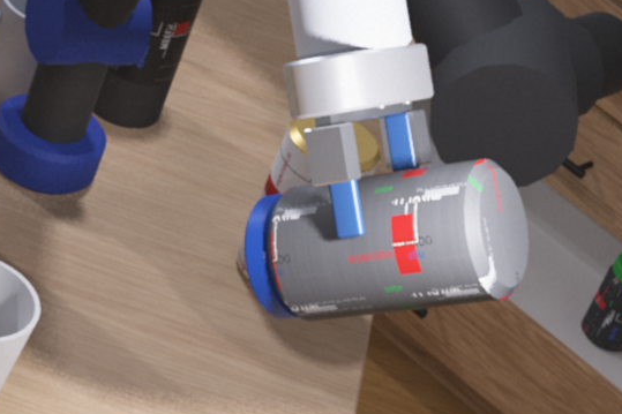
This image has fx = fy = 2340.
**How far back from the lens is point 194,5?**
1.68 m.

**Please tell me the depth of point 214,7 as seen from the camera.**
Looks like 1.92 m.

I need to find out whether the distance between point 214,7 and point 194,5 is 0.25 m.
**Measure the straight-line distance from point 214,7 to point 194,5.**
They're about 0.23 m apart.

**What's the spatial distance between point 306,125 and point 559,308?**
1.18 m or so.

